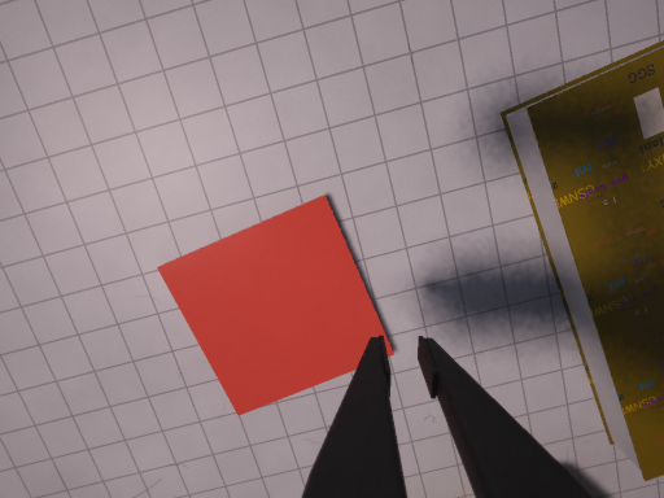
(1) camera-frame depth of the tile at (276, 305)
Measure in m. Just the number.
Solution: 0.216
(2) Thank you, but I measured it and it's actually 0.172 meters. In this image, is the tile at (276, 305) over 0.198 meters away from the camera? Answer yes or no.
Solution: no
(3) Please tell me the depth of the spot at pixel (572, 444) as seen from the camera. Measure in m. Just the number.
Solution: 0.193
